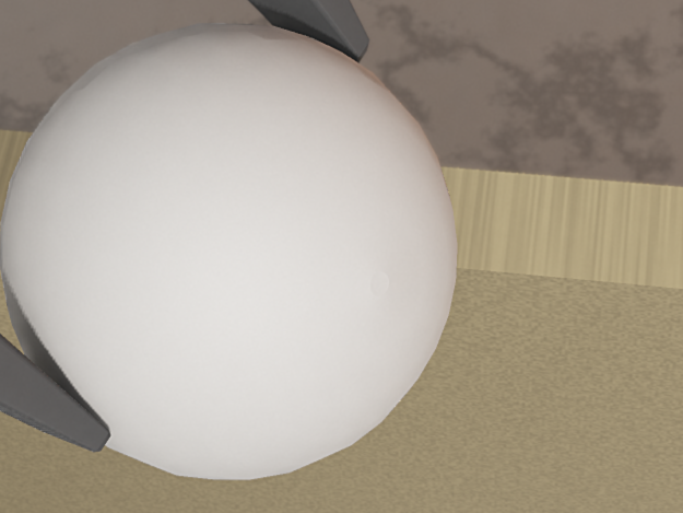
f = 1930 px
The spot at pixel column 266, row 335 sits 25 cm from the camera.
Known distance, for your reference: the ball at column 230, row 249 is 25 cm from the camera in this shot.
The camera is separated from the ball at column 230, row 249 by 25 cm.
